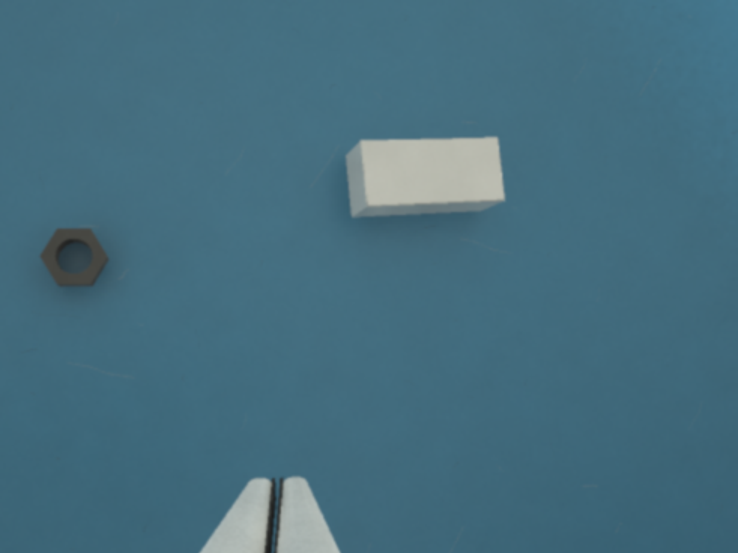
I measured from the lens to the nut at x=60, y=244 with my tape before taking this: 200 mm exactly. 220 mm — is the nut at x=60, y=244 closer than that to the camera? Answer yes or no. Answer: Yes
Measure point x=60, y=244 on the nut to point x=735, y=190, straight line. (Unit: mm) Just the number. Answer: 232
